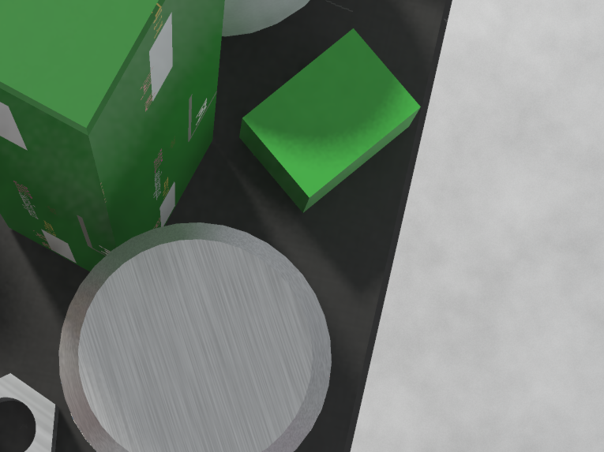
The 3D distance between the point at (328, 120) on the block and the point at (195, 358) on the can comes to 14 centimeters.
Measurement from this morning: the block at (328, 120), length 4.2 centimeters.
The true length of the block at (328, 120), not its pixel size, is 4.2 centimeters.
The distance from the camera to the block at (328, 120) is 41.6 centimeters.
